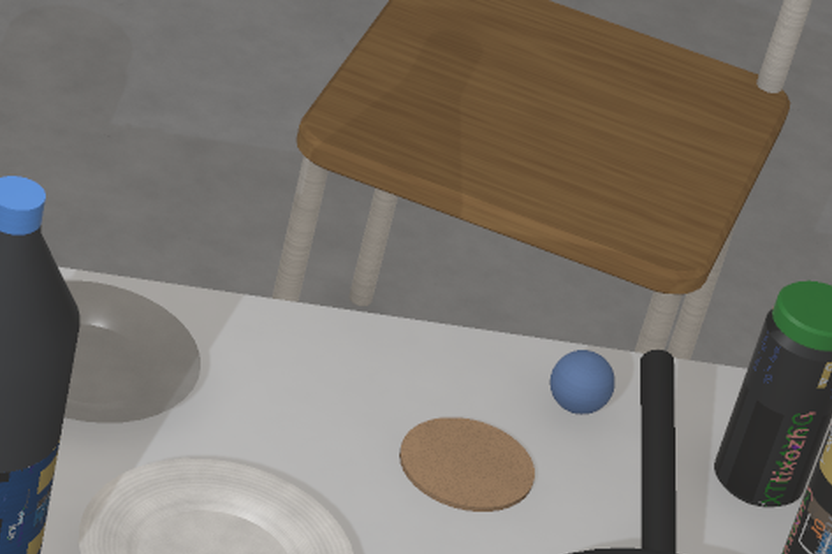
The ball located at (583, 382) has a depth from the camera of 2.05 m.
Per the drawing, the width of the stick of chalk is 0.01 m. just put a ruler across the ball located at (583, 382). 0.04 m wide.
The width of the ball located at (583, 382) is 0.04 m.
